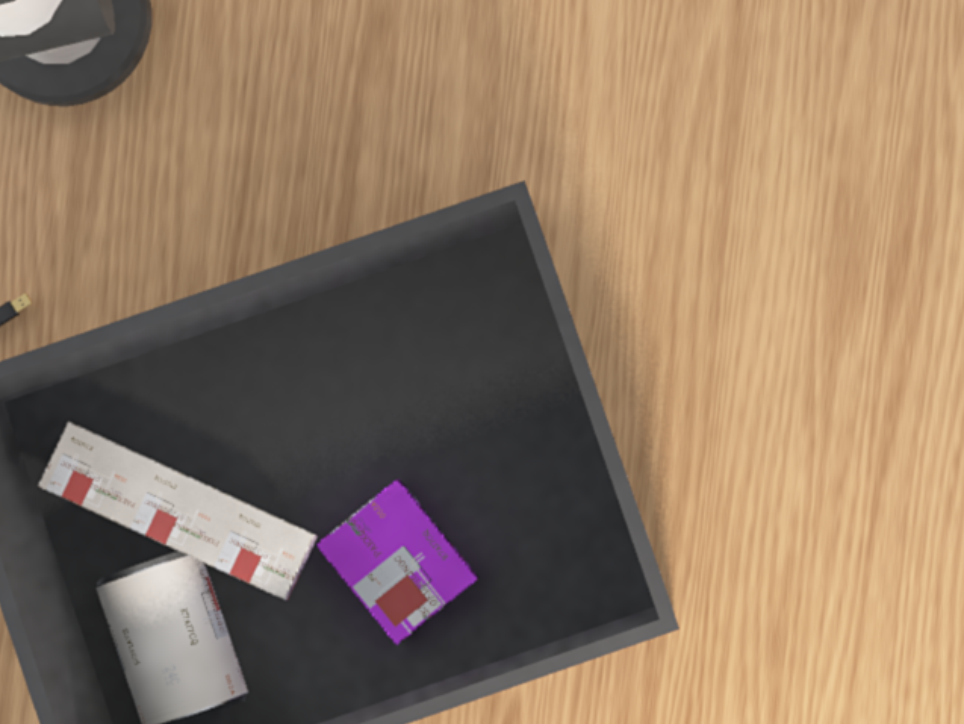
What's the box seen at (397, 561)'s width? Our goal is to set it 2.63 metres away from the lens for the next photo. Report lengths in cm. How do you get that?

Distance: about 250.5 cm
Endpoints: (356, 594), (438, 528)
Span in pixels = sqrt((438 - 356)^2 + (594 - 528)^2) = 105 px
Focal length: about 3670 px
Physical span = distance * span in pixels / focal length = 250.5 * 105 / 3670 = 7.2 cm
